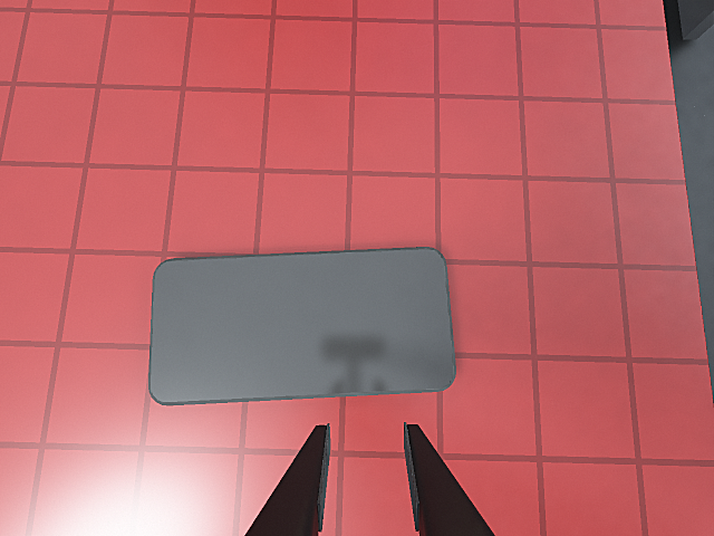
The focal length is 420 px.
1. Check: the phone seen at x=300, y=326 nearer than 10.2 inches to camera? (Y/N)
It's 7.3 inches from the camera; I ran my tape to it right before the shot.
Y.
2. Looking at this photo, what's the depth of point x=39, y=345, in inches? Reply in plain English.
Point x=39, y=345 has a depth from the camera of 7.5 inches.
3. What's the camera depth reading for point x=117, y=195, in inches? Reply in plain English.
Point x=117, y=195 sits 8 inches from the camera.
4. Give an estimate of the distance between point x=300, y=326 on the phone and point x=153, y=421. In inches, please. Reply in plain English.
The Euclidean distance from point x=300, y=326 on the phone to point x=153, y=421 measures 3 inches.
